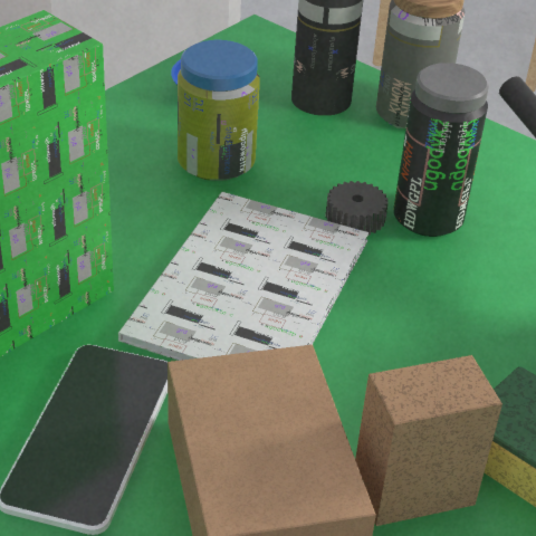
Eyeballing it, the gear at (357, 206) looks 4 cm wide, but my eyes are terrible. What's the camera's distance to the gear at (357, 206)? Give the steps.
True size ≈ 5.3 cm
Edges: (327, 194), (385, 214)
Size in pixels = √((385 − 327)² + (214 − 194)²) = 61 px
Focal length ≈ 1140 px
Depth = focal length × true size ÷ size in pixels = 1140 × 5.3 ÷ 61 = 99.0 cm
